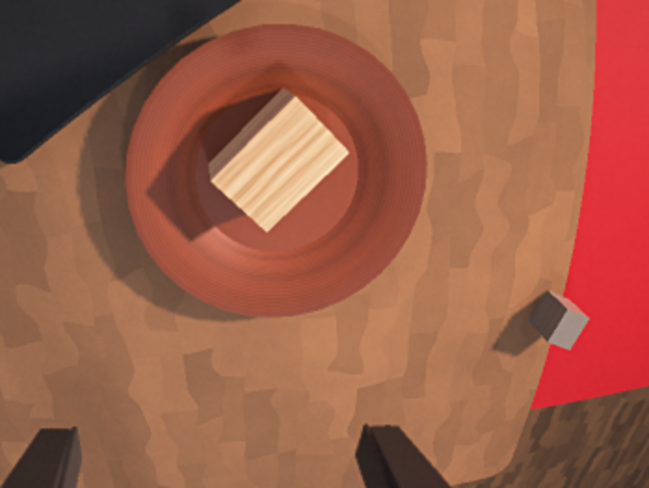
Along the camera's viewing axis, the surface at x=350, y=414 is 32.6 cm out.
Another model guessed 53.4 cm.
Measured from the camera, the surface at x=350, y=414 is 32.6 cm away.
